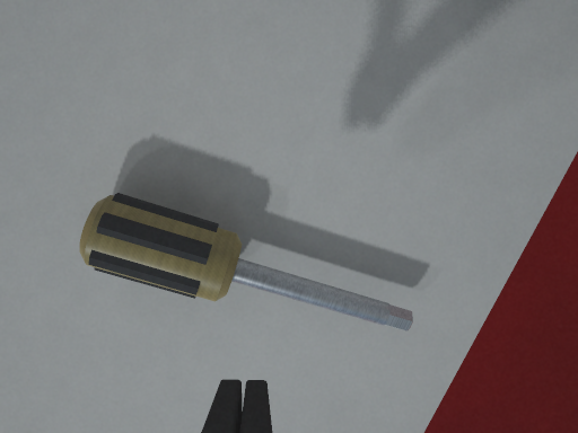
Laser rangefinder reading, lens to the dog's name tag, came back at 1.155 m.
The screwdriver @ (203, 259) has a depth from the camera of 0.151 m.
